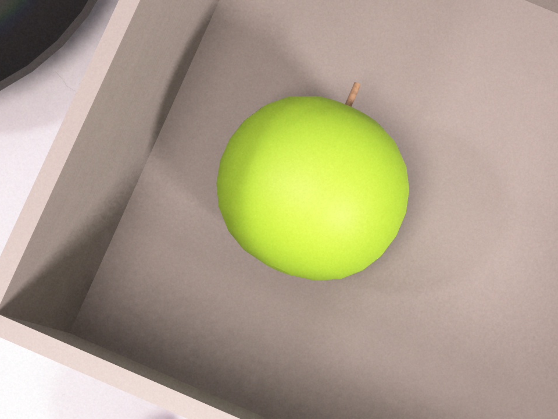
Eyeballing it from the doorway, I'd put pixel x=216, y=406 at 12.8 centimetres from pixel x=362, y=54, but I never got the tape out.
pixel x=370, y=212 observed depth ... 41.4 centimetres.
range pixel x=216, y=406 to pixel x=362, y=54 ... 17.5 centimetres.
